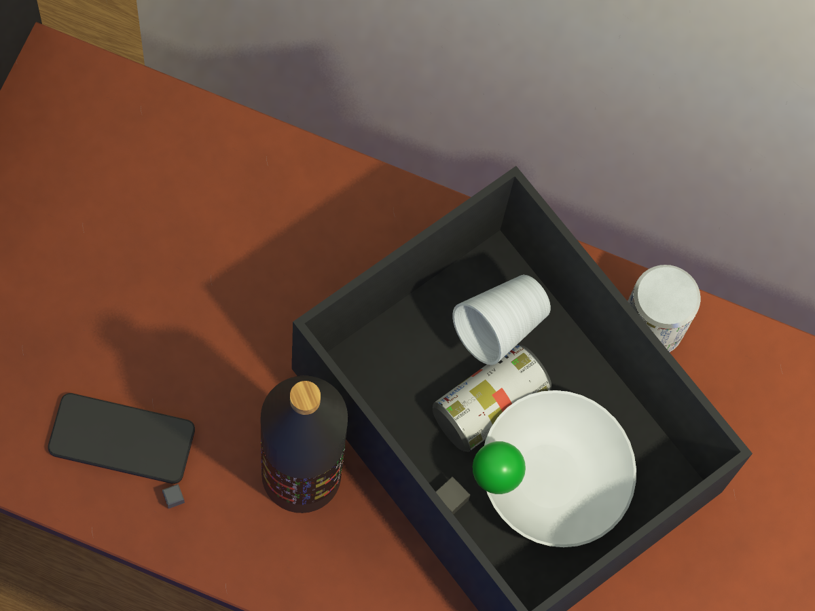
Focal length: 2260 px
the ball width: 0.2 feet
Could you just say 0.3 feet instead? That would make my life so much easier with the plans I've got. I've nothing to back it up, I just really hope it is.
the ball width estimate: 0.2 feet
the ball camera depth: 7.8 feet
